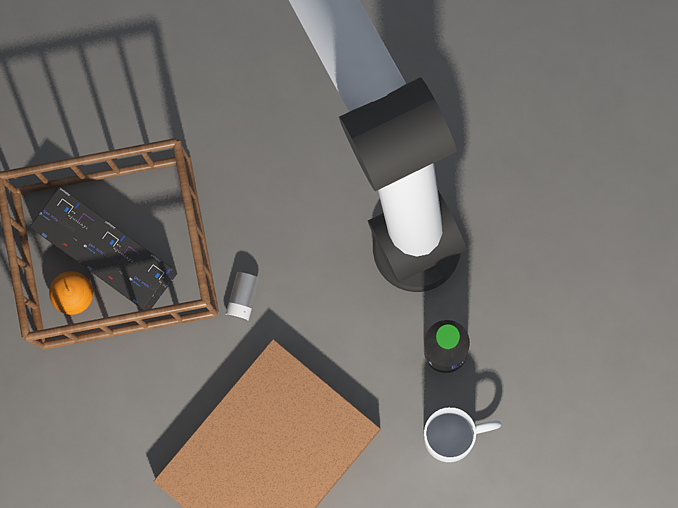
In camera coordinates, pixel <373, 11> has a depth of 3.27 m.
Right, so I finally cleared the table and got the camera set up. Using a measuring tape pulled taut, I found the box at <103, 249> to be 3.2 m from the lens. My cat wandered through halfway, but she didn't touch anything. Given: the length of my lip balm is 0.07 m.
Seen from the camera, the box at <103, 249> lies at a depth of 3.2 m.
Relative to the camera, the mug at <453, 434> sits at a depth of 3.21 m.
